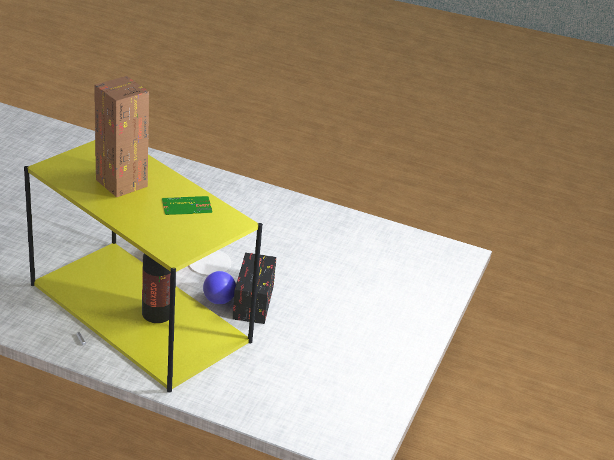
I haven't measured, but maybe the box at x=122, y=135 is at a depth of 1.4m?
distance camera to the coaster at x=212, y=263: 2.37m
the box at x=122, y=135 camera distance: 1.99m
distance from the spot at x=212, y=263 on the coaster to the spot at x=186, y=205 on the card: 0.34m
